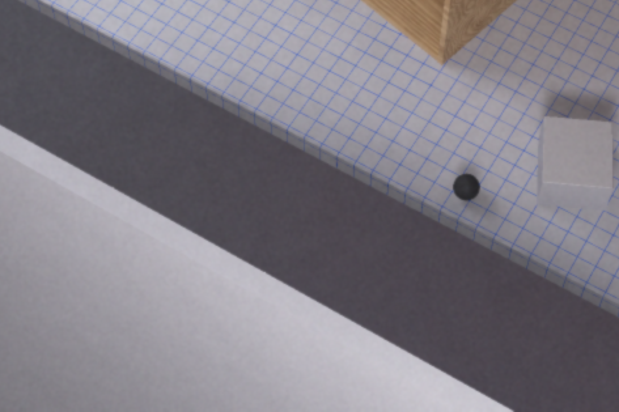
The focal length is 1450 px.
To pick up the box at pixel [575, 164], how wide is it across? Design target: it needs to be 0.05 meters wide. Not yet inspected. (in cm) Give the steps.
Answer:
Distance from the camera ≈ 149.6 cm
Opposite edges: (539, 162), (612, 164)
Span in the image = sqrt((612 - 539)^2 + (164 - 162)^2) = 73 px
True span = distance from the camera * span in the image / focal length = 149.6 * 73 / 1450 = 7.5 cm
